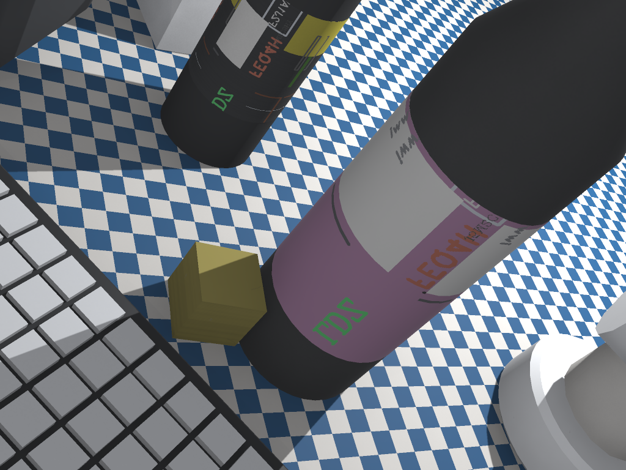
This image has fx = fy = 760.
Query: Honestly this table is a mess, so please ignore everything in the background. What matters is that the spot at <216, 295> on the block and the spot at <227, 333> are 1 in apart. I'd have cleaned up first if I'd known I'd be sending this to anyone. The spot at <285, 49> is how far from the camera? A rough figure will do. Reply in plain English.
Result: Measured from the camera, the spot at <285, 49> is 14 in away.
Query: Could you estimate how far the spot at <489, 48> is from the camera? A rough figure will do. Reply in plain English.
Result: Seen from the camera, the spot at <489, 48> lies at a depth of 9 in.
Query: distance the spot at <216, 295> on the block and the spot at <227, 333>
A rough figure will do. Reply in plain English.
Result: The Euclidean distance from the spot at <216, 295> on the block to the spot at <227, 333> measures 1 in.
